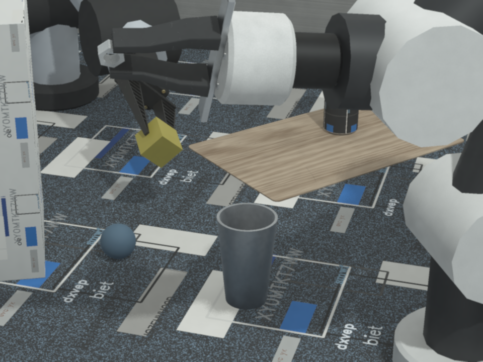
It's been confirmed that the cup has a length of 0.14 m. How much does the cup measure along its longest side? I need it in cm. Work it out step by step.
Real span ≈ 14.0 cm (as stated)
So the length is 14.0 cm.
